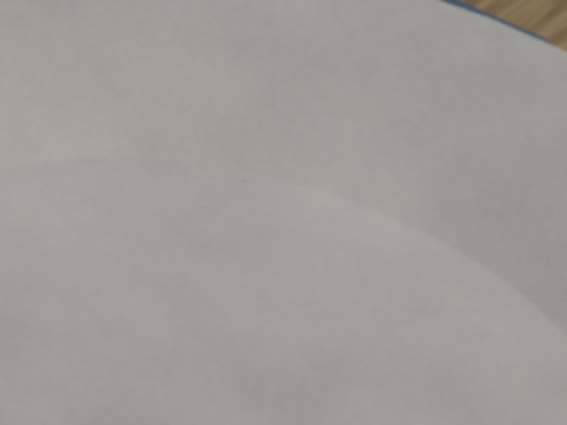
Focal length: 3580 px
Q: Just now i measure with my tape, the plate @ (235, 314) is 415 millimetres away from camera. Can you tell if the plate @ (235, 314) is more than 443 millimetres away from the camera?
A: No
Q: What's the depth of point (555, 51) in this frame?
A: 462 millimetres
